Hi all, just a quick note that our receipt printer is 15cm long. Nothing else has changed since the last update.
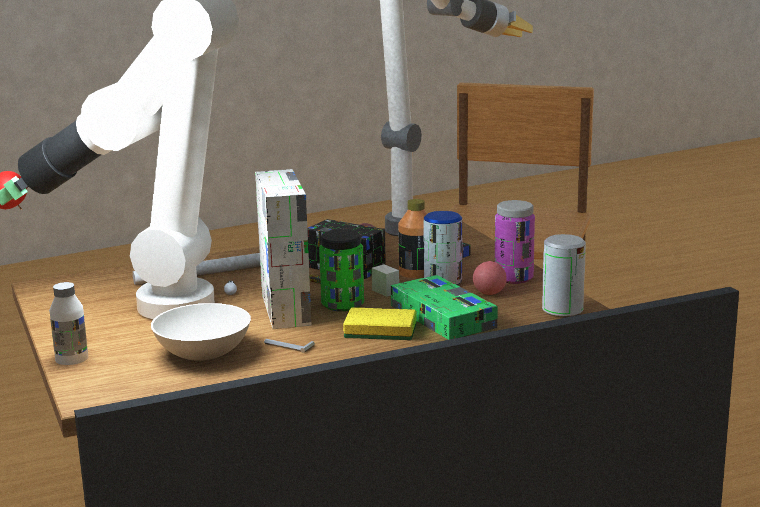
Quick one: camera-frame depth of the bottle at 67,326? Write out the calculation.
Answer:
Actual size: about 12.4 cm
Opposite edges: (63, 282), (72, 363)
Size in the image = sqrt((72 - 63)^2 + (363 - 282)^2) = 81 px
Focal length: about 1180 px
Depth = focal length * actual size / size in the image = 1180 * 12.4 / 81 = 180.6 cm
